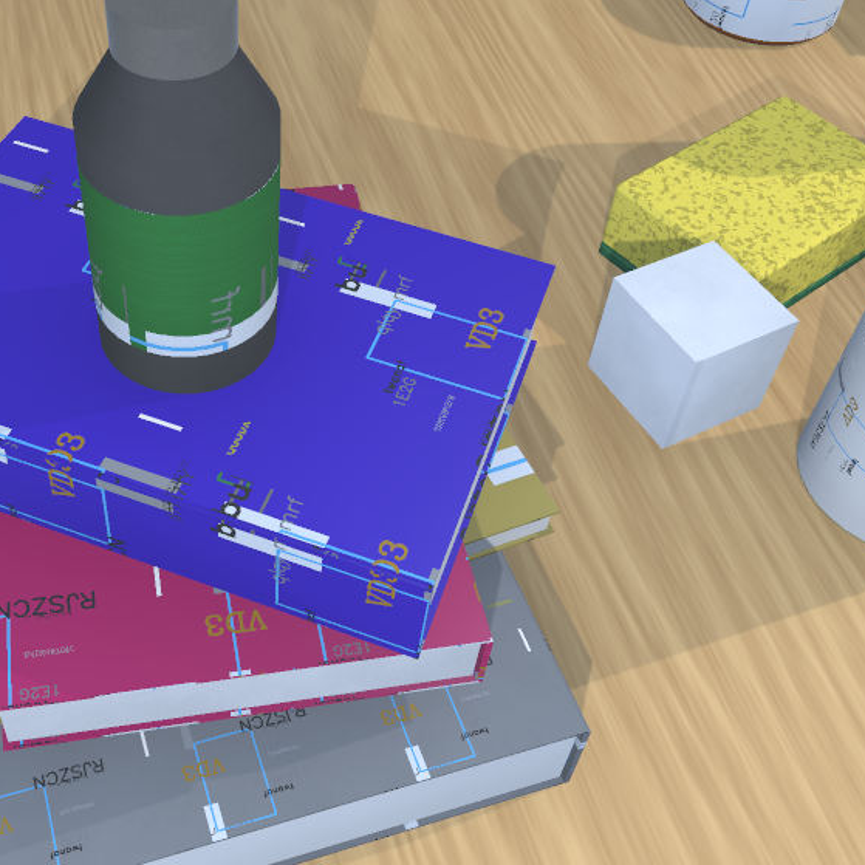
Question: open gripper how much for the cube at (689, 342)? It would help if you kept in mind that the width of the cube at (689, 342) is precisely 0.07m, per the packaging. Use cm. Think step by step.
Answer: True size = 7.0 cm (your figure)
No estimate is needed, so the answer is 7.0 cm.
